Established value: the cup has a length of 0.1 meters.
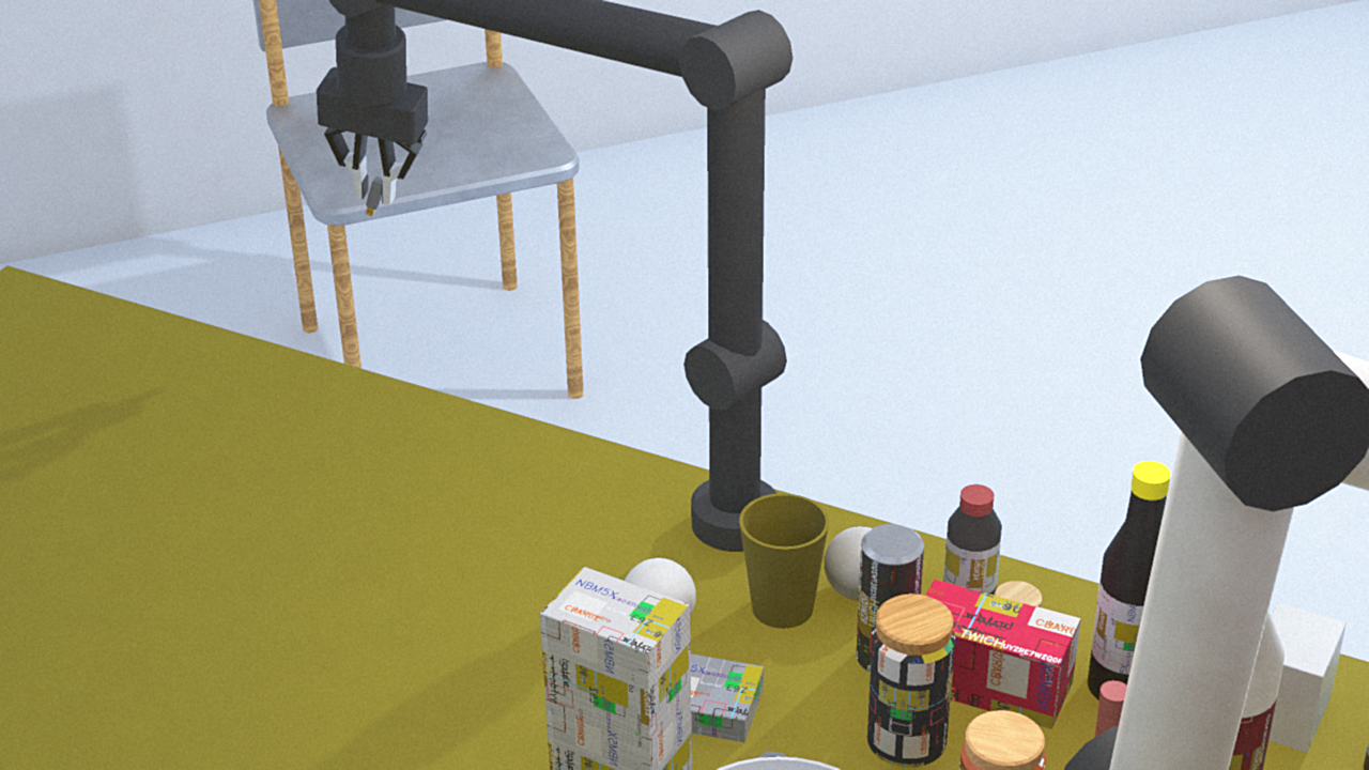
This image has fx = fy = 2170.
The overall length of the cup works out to 0.1 meters.
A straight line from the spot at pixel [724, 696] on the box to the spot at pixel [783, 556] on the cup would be 0.11 meters long.
